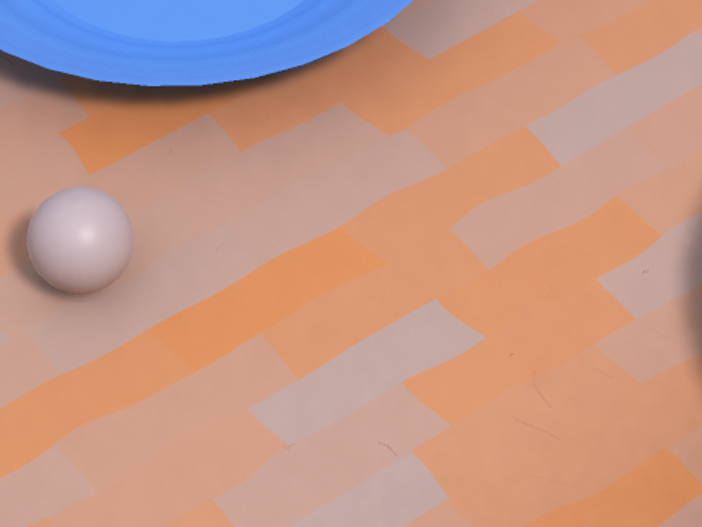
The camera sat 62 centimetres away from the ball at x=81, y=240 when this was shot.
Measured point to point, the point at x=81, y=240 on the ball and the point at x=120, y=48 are 6.4 centimetres apart.
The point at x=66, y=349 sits 62.5 centimetres from the camera.
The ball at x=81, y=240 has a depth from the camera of 62 centimetres.
